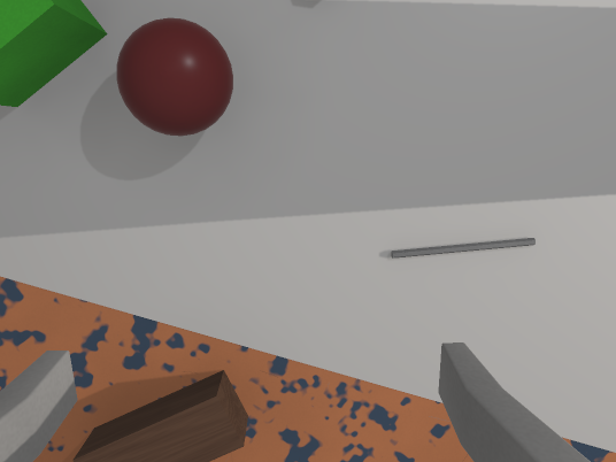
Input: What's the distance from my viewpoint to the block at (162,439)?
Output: The block at (162,439) sits about 20 centimeters away.
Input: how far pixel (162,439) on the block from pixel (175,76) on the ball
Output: Looks like 14 centimeters.
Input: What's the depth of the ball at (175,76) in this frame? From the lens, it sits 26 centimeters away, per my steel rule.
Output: The depth is 26 centimeters.
